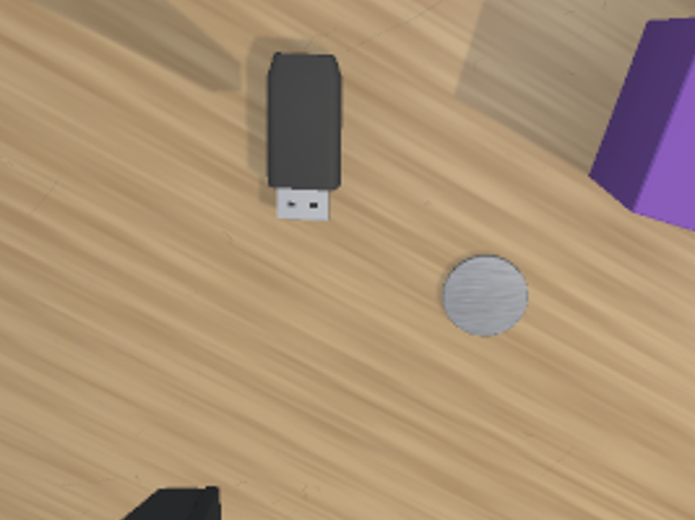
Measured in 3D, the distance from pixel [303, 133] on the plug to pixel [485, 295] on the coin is 7 cm.
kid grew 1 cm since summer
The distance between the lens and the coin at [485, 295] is 21 cm.
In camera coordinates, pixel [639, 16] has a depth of 18 cm.
